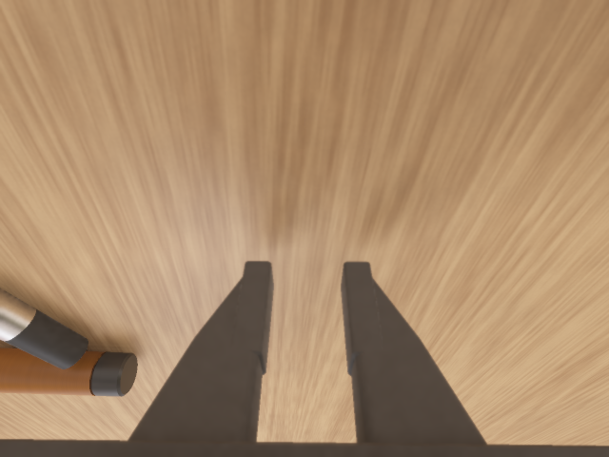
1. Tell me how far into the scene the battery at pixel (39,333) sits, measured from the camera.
127 millimeters
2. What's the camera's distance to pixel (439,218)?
99 millimeters
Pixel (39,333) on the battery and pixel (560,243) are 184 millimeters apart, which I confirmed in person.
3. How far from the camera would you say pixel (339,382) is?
174 millimeters
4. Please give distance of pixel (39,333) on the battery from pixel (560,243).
184 millimeters
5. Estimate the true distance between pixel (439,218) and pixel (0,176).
120 millimeters
